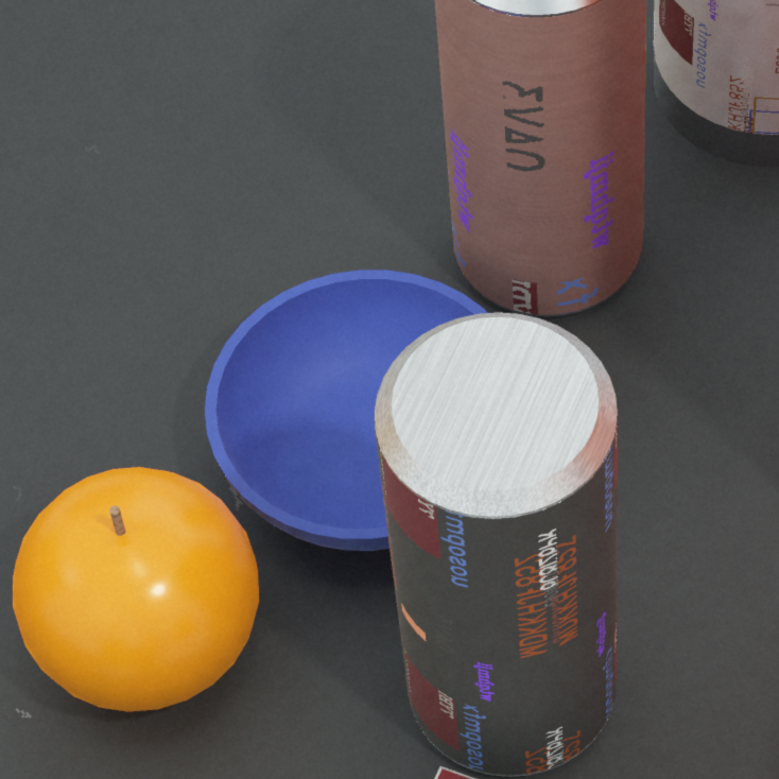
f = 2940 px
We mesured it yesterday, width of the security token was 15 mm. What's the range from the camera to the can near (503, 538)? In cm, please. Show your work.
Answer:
Actual span ≈ 5.2 cm
Edges: (390, 544), (617, 544)
Span in pixels = 617 − 390 = 227 px
Depth = focal length × actual span / span in pixels = 2940 × 5.2 / 227 = 67.3 cm
